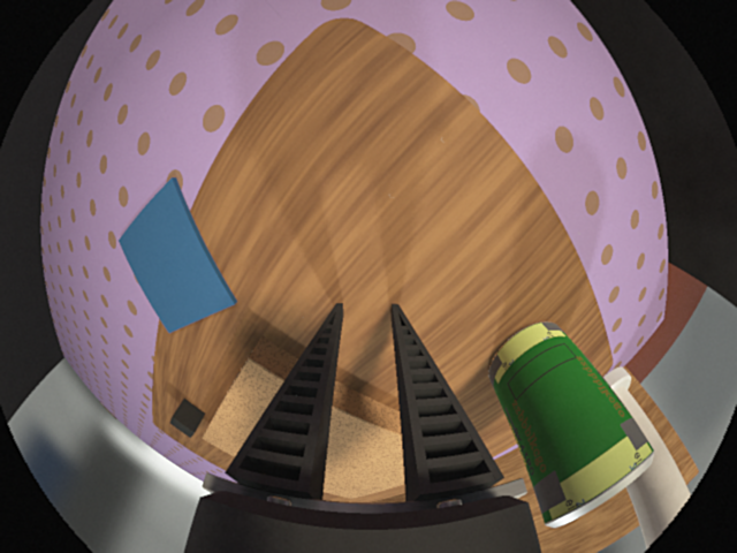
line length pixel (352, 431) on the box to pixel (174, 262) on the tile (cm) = 16.8
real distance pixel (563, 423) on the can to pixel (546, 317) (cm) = 8.2
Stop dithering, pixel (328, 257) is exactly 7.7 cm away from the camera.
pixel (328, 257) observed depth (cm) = 7.7
